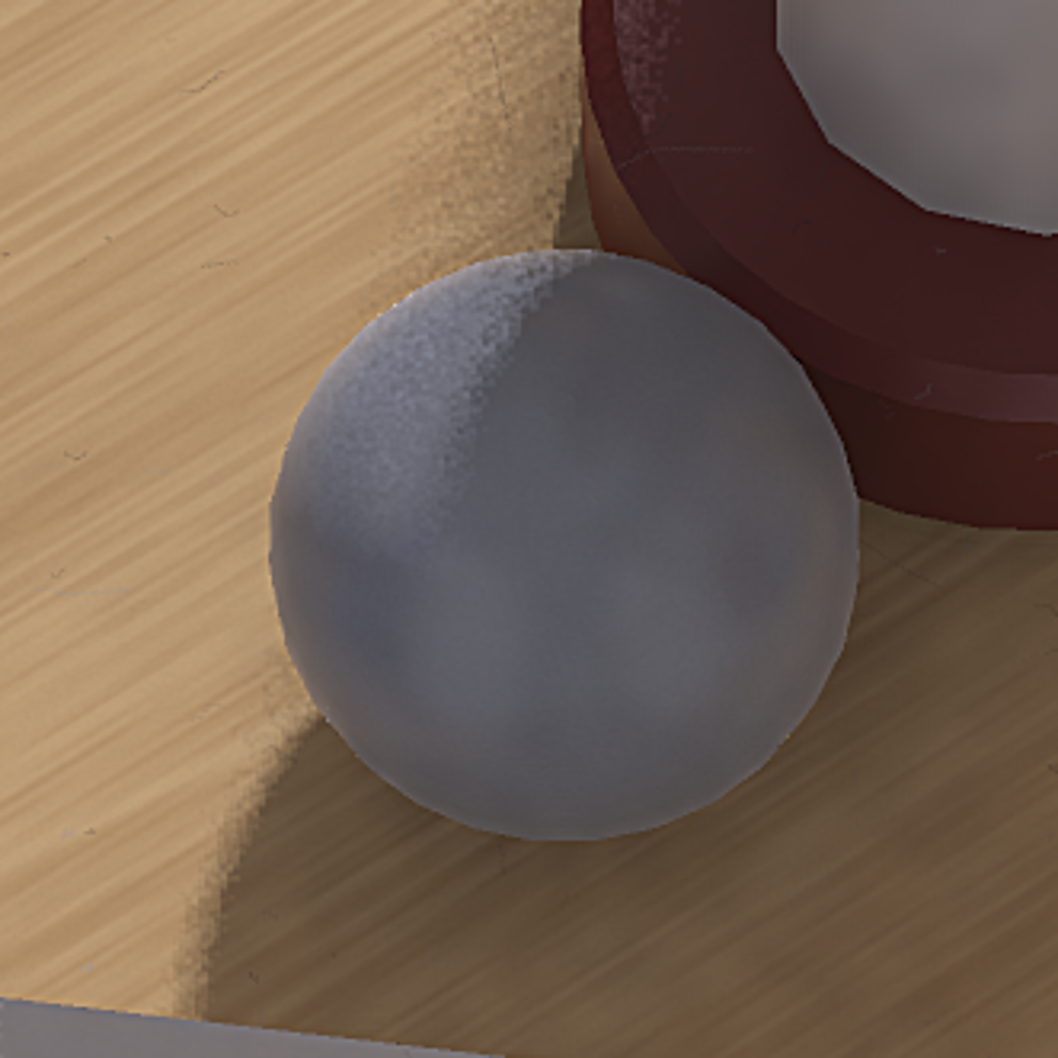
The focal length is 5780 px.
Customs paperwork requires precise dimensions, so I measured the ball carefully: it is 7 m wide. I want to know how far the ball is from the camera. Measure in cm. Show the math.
7 m can't be right, so I'll go by the picture.
Physical size ~ 6.5 cm
Endpoints: (270, 544), (858, 544)
Size in pixels = 858 - 270 = 588 px
Depth = focal length * physical size / size in pixels = 5780 * 6.5 / 588 = 63.9 cm
